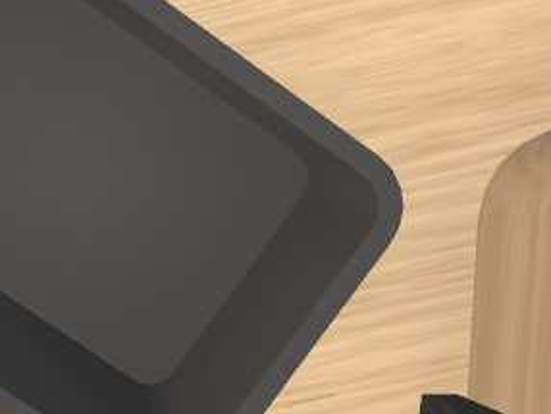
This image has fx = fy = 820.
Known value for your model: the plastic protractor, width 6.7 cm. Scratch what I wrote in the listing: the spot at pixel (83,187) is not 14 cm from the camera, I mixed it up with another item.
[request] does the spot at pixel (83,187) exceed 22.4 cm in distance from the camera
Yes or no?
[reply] No.
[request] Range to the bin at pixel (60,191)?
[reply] Approx. 17.8 cm.
